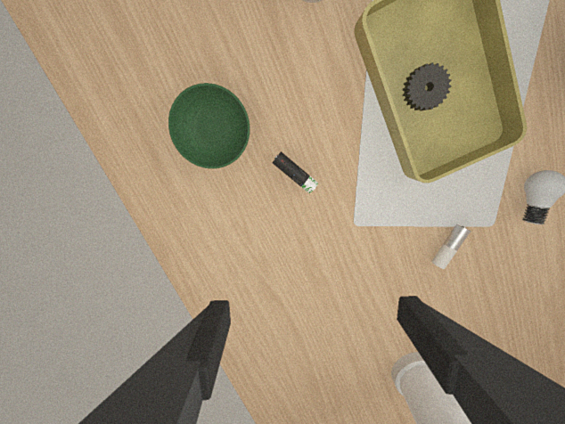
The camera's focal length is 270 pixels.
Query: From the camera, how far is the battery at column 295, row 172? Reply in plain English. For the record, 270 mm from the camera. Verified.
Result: 270 mm.
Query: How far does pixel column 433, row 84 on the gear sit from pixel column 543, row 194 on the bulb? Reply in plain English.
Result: Straight line: 157 mm.
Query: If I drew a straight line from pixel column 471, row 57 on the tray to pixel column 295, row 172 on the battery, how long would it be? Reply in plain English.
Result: It comes to 196 mm.
